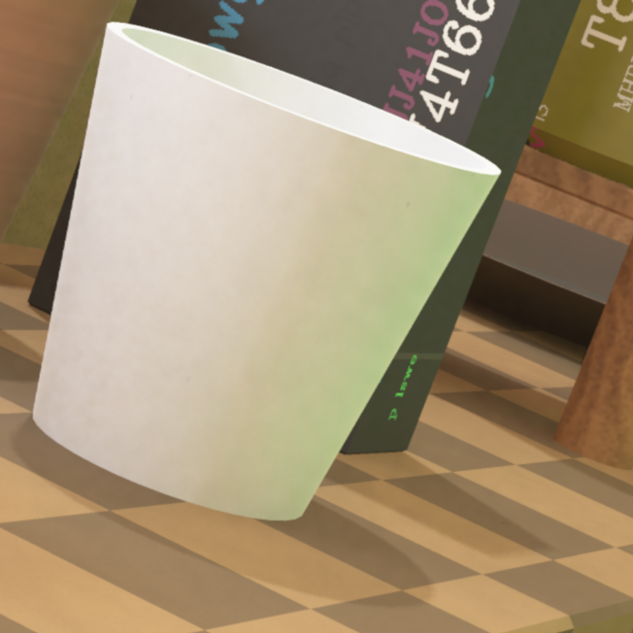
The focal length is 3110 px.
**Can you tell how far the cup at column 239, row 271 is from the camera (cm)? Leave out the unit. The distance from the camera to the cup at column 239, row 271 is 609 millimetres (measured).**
60.9

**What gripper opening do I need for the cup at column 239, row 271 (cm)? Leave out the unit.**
7.2

